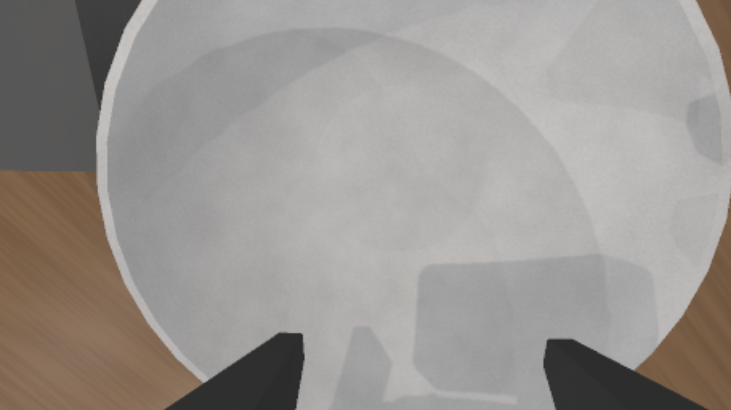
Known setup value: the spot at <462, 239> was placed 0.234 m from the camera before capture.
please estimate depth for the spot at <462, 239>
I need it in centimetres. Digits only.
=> 23.4
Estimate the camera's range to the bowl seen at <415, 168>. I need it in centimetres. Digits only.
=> 22.5
